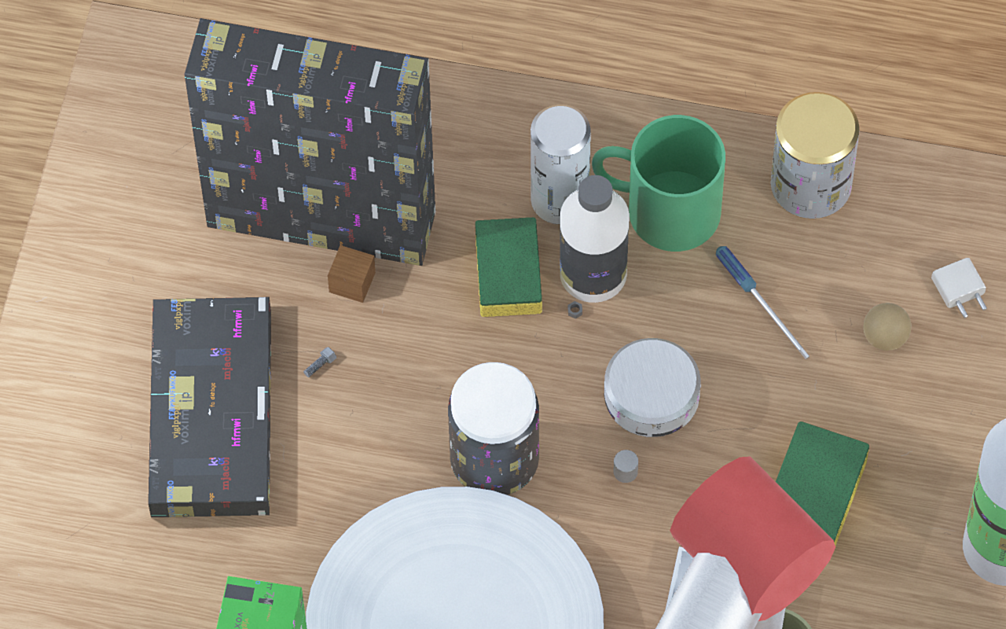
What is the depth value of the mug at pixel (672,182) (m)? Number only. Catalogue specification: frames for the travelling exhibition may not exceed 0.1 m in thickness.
3.78

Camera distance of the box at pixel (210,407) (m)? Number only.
3.65

